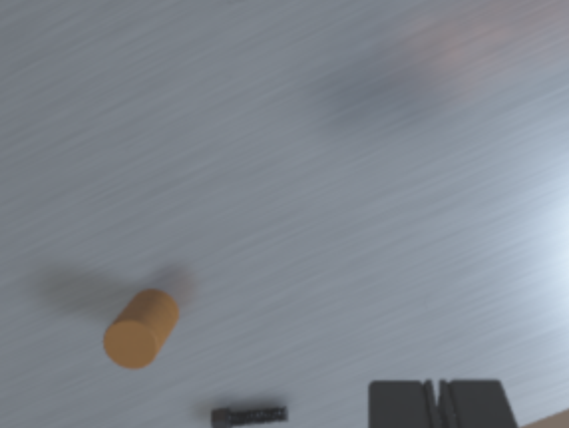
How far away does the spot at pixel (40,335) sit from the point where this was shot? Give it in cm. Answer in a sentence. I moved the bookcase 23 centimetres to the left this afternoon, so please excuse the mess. I'd estimate 35.4 cm.
